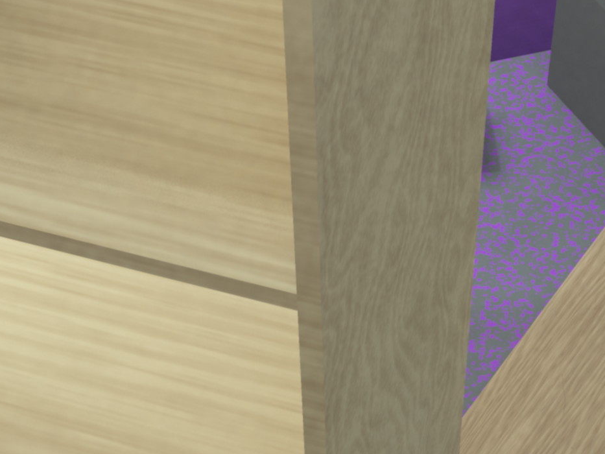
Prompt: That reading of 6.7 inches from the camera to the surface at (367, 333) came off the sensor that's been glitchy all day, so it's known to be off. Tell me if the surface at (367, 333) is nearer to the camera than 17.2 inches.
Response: No

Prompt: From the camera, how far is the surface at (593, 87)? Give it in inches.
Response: 45.9 inches or so.

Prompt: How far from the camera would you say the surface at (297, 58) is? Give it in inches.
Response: Depth: 15.8 inches.

